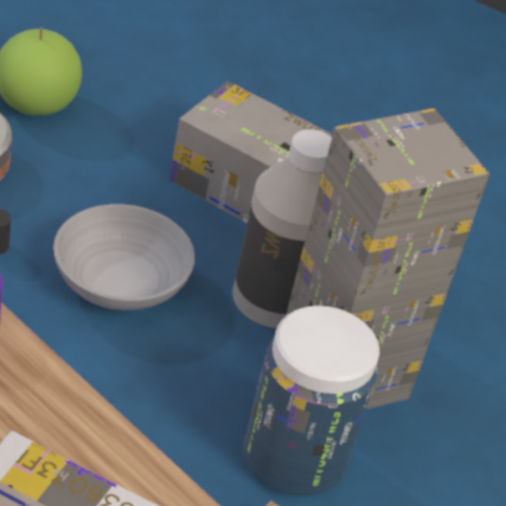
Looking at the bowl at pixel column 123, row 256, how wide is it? 0.102 m
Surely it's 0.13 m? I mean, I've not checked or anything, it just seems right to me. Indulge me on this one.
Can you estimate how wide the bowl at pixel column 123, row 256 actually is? 0.102 m
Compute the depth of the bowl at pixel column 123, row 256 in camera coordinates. 1.148 m
